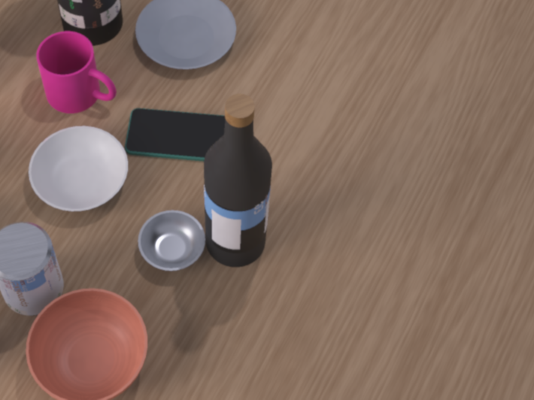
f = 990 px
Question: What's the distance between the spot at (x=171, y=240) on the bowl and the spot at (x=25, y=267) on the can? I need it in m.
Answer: That's roughly 0.209 m.

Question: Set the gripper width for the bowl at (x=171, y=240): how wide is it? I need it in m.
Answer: It's about 0.082 m across.

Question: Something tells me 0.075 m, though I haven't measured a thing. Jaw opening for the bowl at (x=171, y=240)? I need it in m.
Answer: About 0.082 m across.

